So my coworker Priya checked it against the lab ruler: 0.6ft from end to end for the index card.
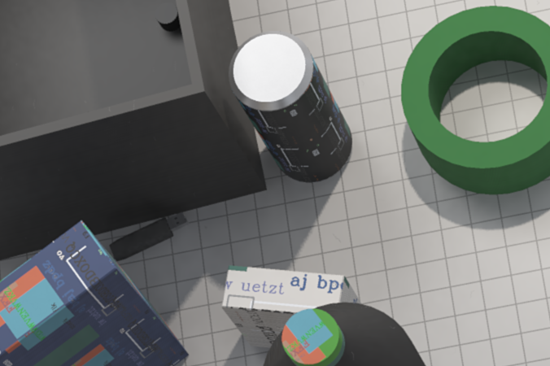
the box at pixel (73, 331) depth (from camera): 5.3ft
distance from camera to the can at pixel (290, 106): 5.4ft
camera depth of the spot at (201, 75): 5.3ft
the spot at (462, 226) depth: 5.7ft
